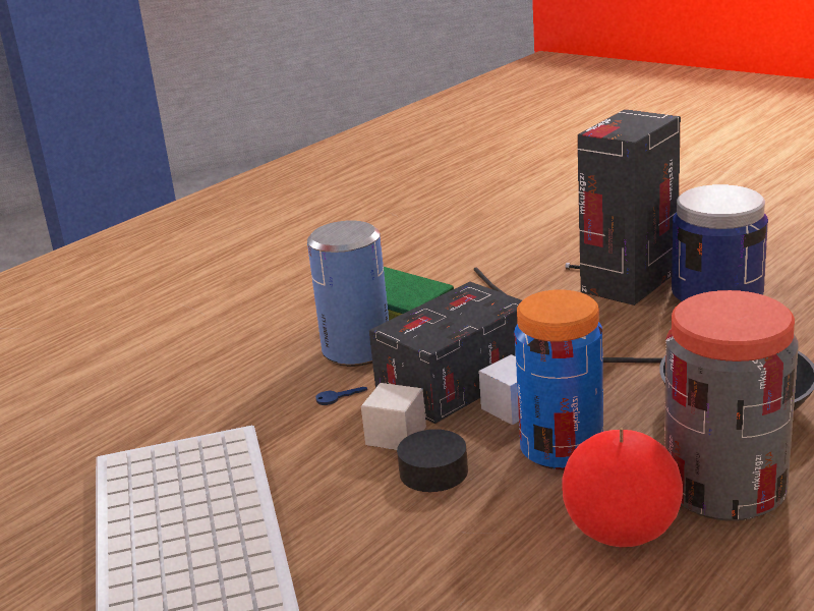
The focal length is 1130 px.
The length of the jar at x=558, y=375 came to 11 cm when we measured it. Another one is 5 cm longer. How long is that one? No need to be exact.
16 cm
